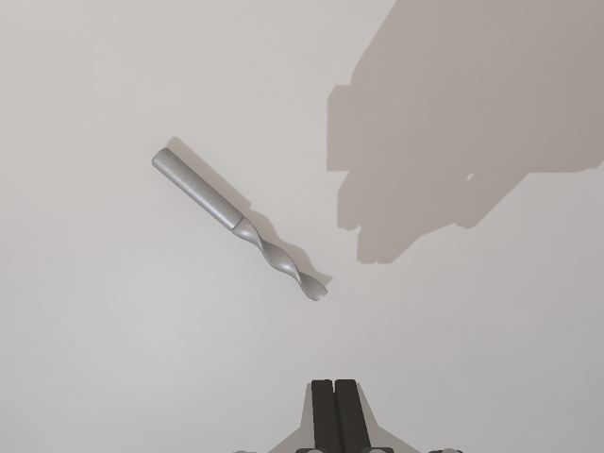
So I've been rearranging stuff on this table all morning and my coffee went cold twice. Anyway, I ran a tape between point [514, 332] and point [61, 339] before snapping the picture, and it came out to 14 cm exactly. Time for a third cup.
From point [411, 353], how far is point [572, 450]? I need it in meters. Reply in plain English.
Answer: It comes to 0.079 meters.
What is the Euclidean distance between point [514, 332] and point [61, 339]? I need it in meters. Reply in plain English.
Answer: From what you told me, 0.14 meters.
